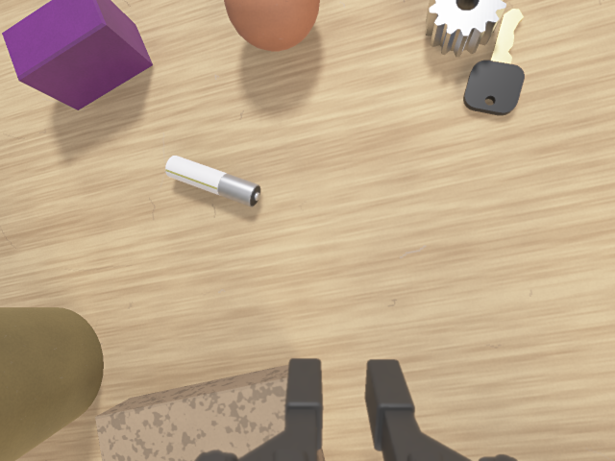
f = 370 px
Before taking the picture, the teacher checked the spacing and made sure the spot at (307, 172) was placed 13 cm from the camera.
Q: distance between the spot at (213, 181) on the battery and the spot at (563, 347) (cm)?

12.1 cm

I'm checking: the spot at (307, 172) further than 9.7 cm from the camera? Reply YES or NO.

YES

